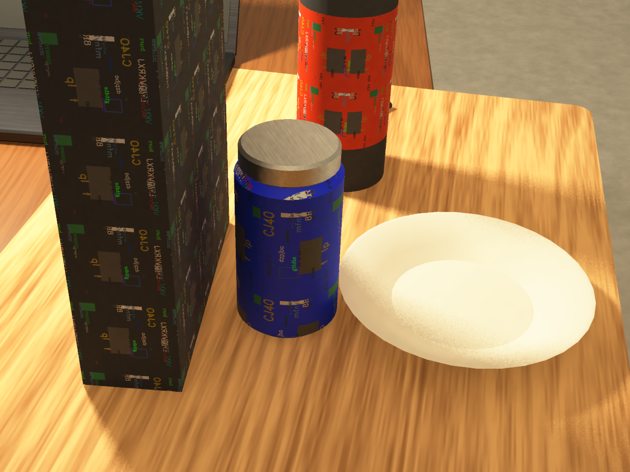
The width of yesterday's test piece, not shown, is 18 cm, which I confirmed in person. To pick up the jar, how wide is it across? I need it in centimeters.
7 cm
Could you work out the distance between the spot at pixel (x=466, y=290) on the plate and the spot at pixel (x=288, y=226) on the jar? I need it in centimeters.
16 cm
